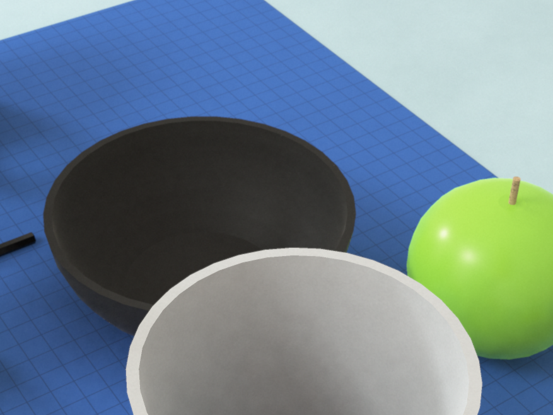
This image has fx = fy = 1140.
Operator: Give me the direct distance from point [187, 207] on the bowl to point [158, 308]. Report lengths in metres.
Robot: 0.172 metres
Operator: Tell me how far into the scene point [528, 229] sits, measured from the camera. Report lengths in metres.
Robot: 0.373 metres
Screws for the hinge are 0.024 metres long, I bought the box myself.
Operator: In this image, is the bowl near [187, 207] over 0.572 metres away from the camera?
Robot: no
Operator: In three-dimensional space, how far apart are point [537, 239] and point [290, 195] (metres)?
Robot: 0.107 metres
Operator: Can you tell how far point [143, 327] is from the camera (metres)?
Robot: 0.276 metres
